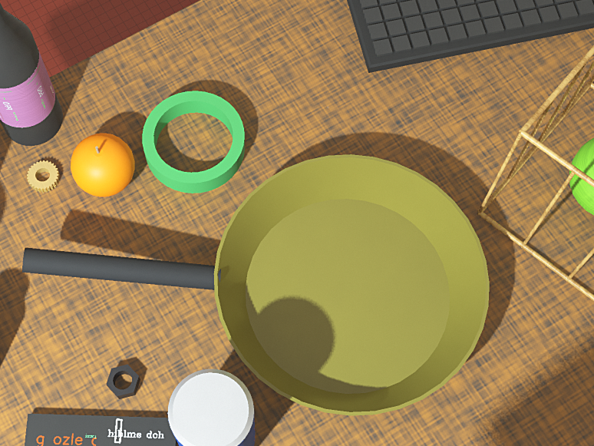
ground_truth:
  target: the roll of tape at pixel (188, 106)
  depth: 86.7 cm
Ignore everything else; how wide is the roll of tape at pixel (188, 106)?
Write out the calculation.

Distance ≈ 86.7 cm (given)
Endpoints: (143, 147), (244, 137)
Apparent span = √((244 − 143)² + (147 − 137)²) = 101 px
Focal length ≈ 1010 px
Real span = distance × apparent span / focal length = 86.7 × 101 / 1010 = 8.7 cm
